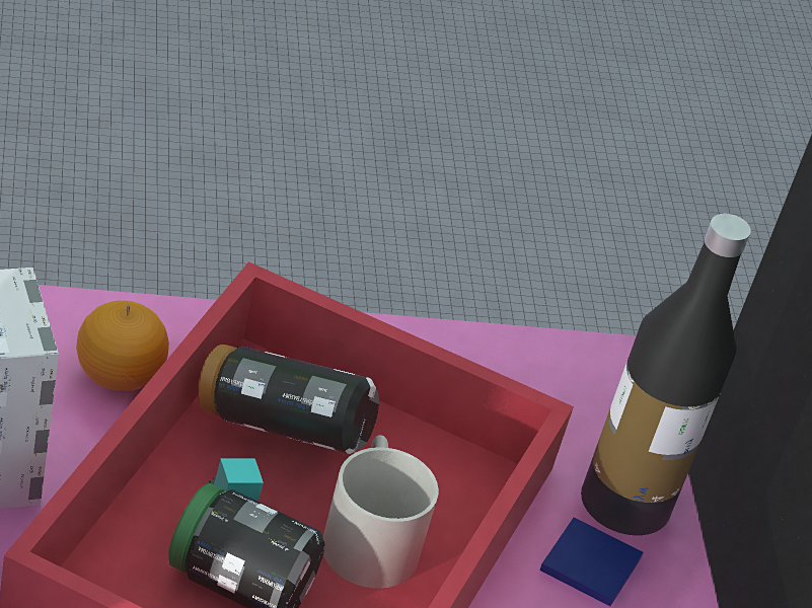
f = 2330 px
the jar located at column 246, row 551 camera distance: 5.7 ft.
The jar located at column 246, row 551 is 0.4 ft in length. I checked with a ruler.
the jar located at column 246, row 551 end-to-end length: 0.4 ft.
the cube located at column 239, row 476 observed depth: 6.5 ft.
